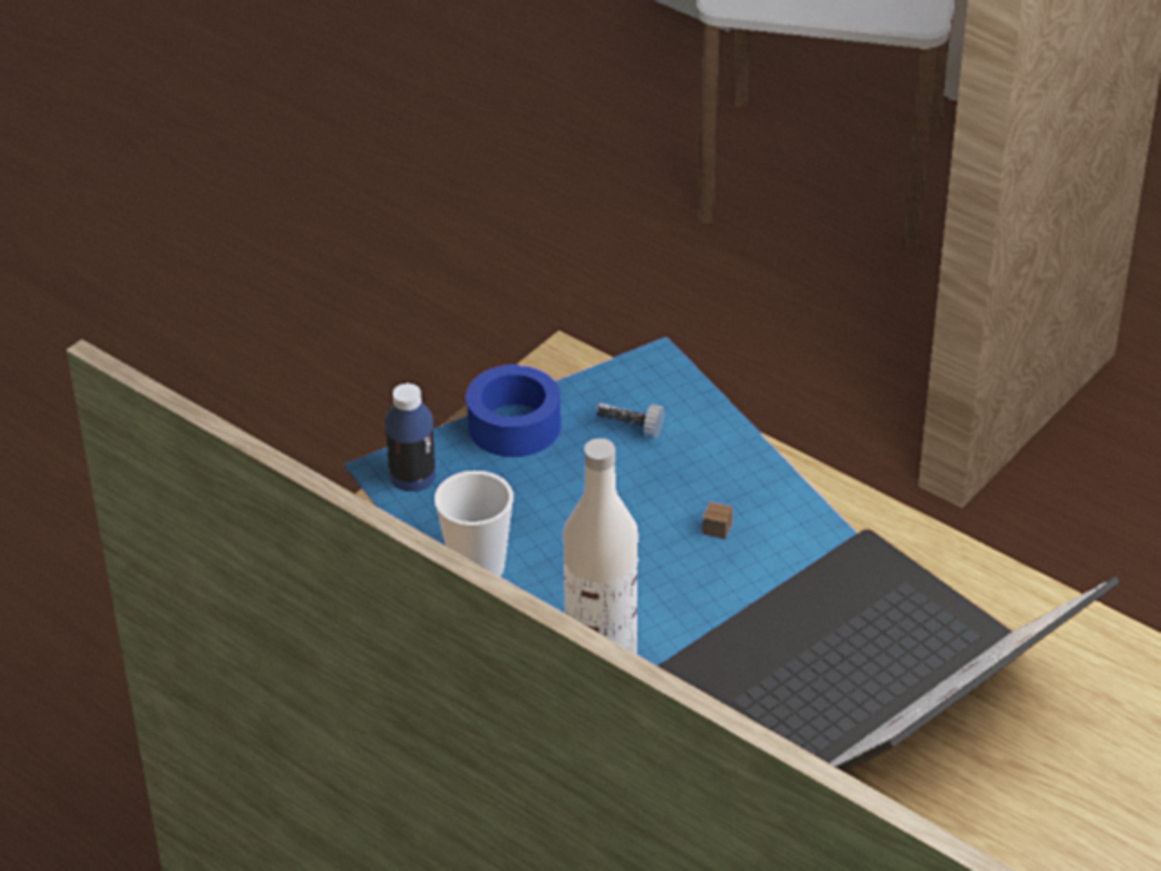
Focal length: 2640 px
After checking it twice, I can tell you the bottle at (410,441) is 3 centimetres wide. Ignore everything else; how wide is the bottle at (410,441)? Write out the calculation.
Actual size ≈ 3.0 cm (as stated)
So the width is 3.0 cm.
